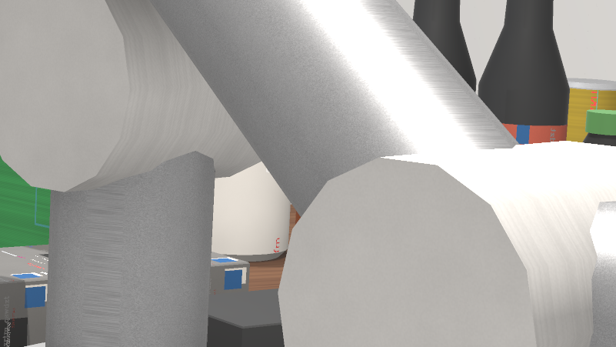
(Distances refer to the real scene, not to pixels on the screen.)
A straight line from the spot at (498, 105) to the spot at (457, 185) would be 0.671 meters long.
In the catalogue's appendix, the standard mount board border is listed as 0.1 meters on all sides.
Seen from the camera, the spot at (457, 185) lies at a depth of 0.492 meters.
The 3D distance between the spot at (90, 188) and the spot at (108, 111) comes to 0.043 meters.
